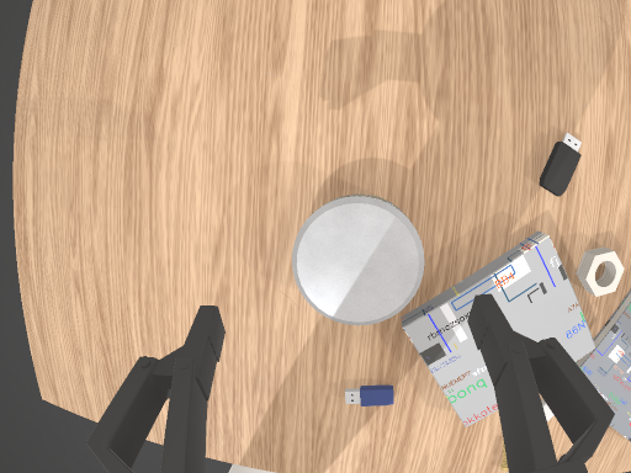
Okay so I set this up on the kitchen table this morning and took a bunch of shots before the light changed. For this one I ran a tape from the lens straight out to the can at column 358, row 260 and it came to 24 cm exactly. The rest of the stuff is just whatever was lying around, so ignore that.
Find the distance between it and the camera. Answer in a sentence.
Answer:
The answer is 24 cm.
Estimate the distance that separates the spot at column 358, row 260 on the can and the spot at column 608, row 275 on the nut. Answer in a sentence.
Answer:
It comes to 19.9 cm.
